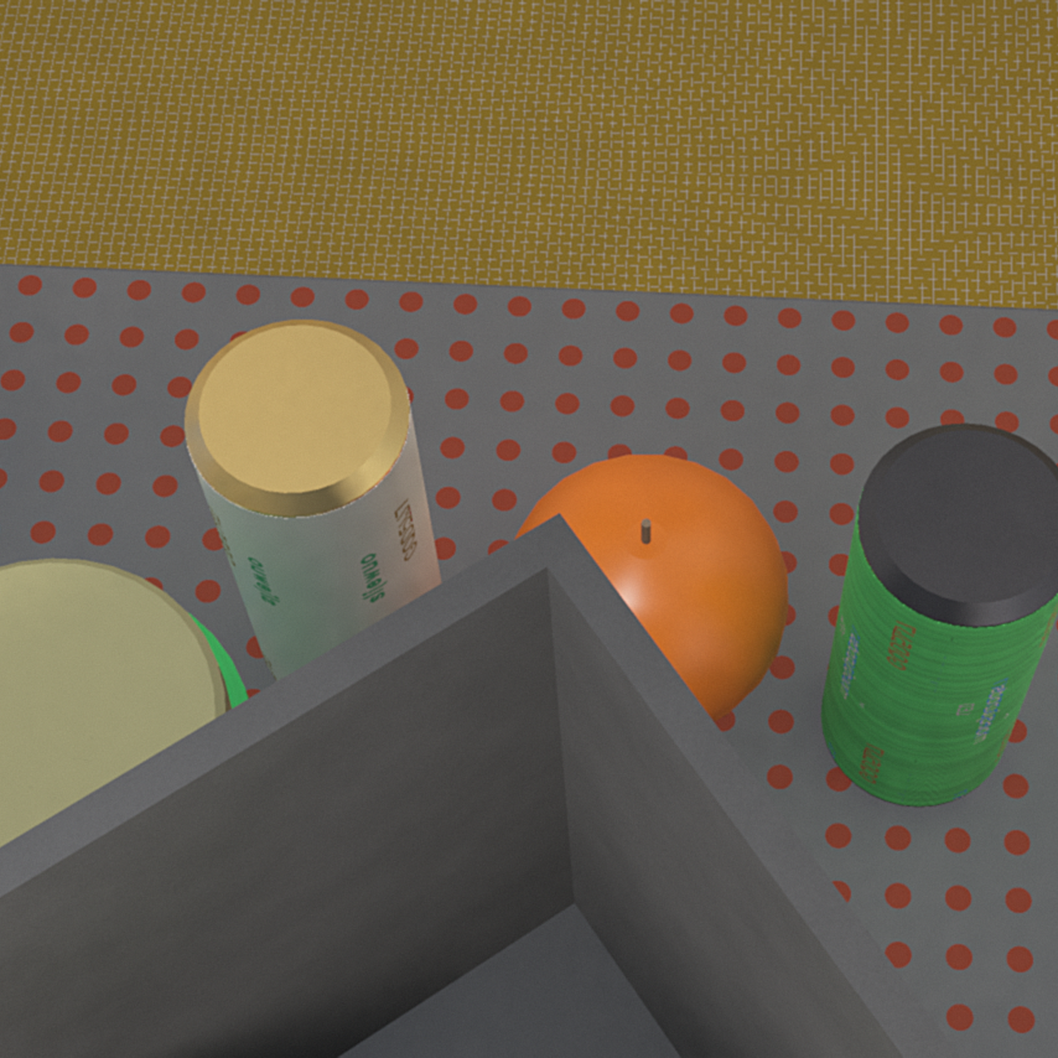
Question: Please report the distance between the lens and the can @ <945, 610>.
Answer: 552 mm

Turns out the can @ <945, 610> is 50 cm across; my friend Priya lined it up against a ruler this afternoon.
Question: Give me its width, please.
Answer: I think there's been a mix-up: it looks like 50 mm, not 50 cm.

